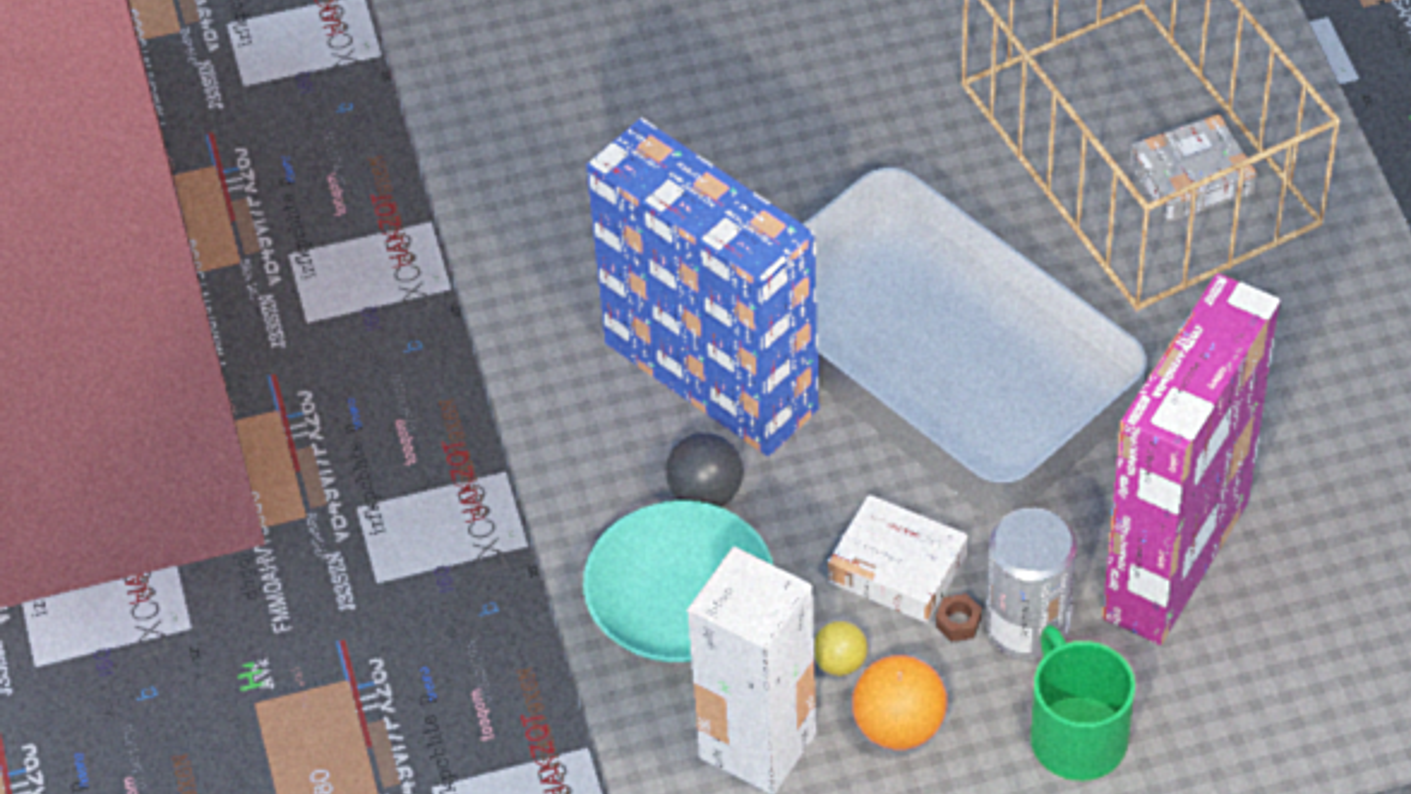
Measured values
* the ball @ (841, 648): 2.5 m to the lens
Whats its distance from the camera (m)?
2.5 m
